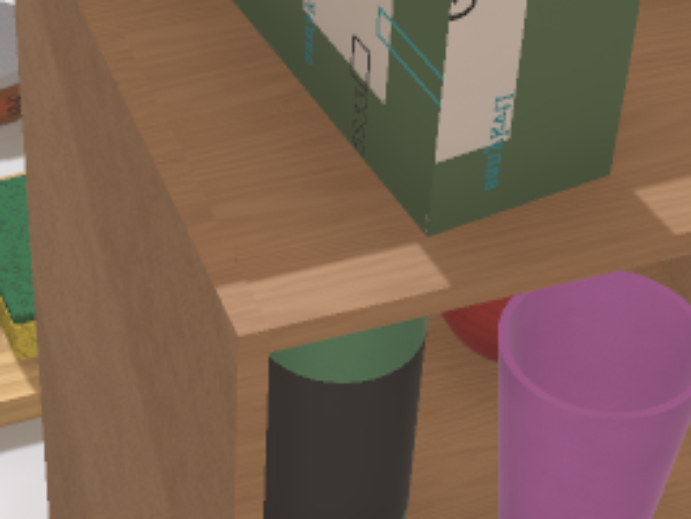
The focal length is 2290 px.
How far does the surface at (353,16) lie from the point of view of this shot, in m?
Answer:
0.632 meters.
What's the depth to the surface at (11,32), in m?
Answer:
1.304 meters.
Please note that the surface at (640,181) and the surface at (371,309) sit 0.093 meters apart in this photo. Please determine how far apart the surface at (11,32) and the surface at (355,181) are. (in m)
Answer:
0.689 meters.
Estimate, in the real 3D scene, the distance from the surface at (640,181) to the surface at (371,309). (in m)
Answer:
0.093 meters.
